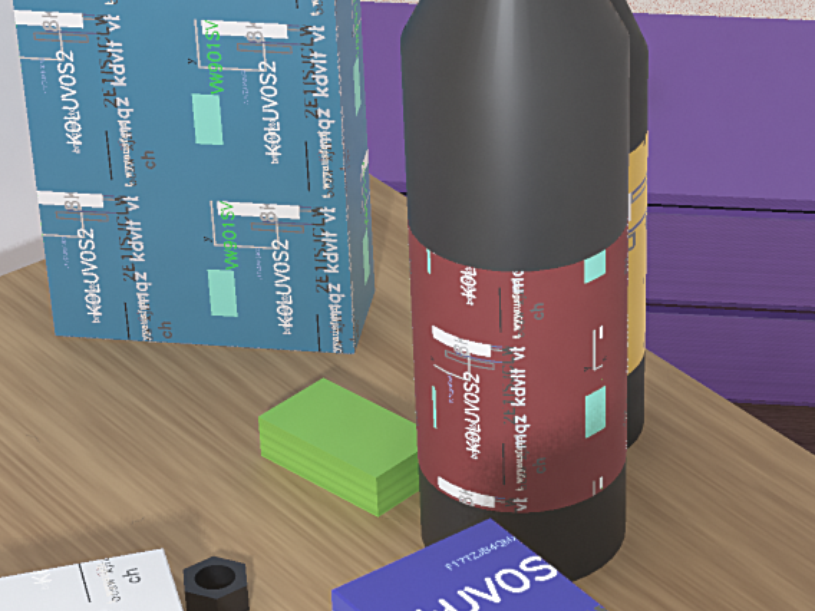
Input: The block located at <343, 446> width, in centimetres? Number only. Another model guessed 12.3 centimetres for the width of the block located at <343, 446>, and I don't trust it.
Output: 4.6
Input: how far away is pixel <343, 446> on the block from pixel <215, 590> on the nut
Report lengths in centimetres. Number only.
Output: 10.3
